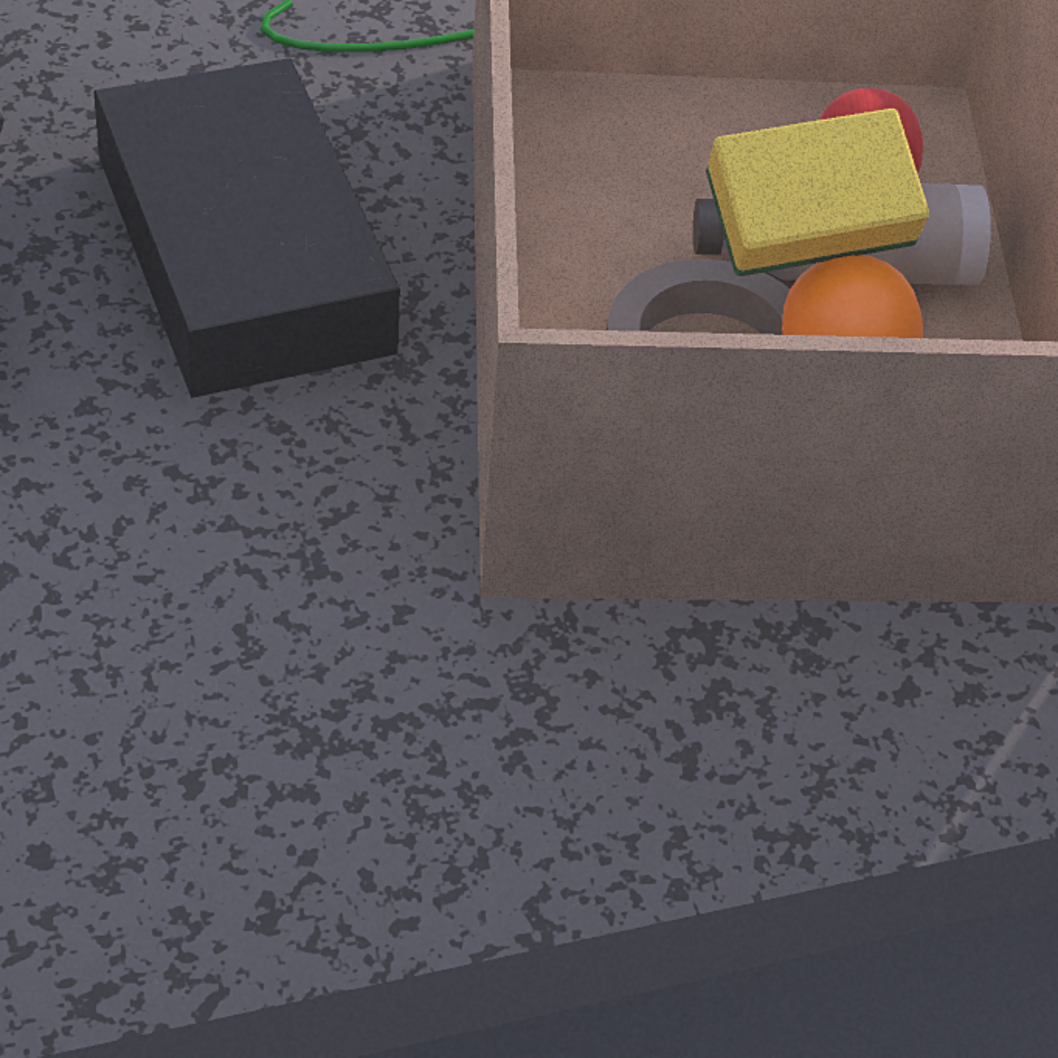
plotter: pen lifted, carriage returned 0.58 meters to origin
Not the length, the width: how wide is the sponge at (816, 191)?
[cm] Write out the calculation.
Distance ≈ 124.5 cm
Edge pixels: (805, 123), (829, 260)
Size in pixels = √((829 - 805)² + (260 - 123)²) = 139 px
Focal length ≈ 2540 px
Real size = distance · size in pixels / focal length = 124.5 · 139 / 2540 = 6.8 cm
